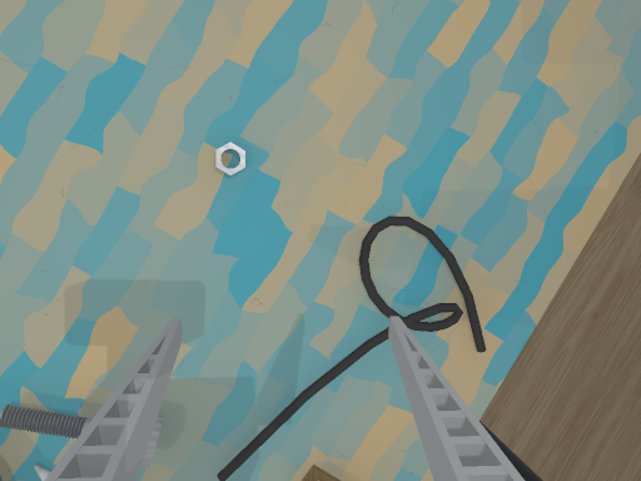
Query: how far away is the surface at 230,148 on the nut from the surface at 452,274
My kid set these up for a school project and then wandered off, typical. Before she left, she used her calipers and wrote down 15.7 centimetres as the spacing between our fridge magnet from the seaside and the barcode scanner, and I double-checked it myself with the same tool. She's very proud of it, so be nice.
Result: Roughly 16 centimetres in a straight line.
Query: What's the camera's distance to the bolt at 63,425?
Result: The depth is 26 centimetres.
